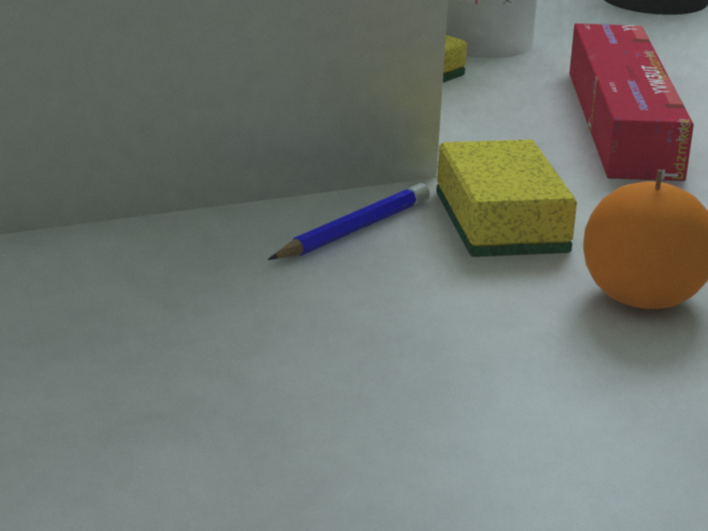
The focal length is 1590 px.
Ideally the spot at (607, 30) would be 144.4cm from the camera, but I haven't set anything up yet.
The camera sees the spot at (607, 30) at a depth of 110.6cm.
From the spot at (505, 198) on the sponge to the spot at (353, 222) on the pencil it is 8.6cm.
